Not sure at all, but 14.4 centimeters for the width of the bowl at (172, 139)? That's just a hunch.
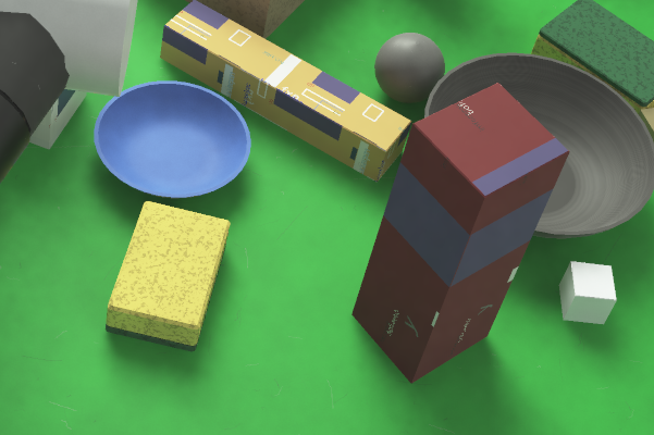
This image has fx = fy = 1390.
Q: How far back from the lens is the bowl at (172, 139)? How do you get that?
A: Actual size ≈ 11.2 cm
Opposite edges: (95, 139), (249, 139)
Size in pixels = 249 − 95 = 154 px
Distance = focal length × actual size ÷ size in pixels = 1390 × 11.2 ÷ 154 = 101.1 cm
